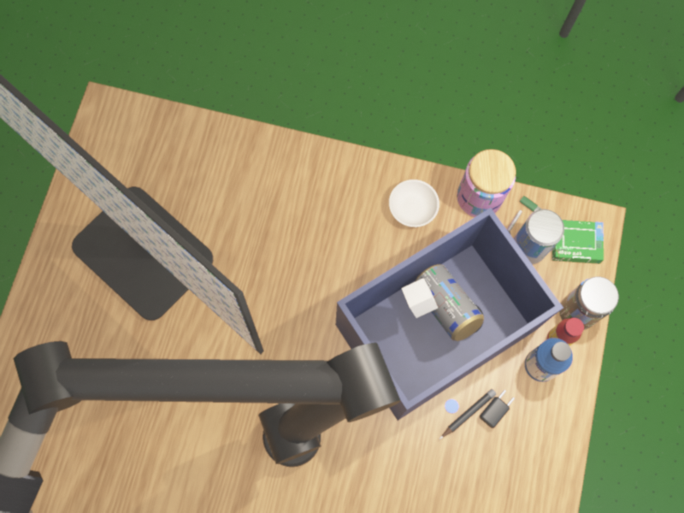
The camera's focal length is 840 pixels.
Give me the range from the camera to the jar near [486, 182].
I'd estimate 1.44 m.
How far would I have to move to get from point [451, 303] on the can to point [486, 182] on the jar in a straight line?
approx 0.22 m
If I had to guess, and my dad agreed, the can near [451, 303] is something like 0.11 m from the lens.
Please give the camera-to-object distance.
Depth: 1.39 m.
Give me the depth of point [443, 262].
Close to 1.52 m.
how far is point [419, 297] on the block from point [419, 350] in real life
About 0.15 m.
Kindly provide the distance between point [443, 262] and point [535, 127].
1.01 m
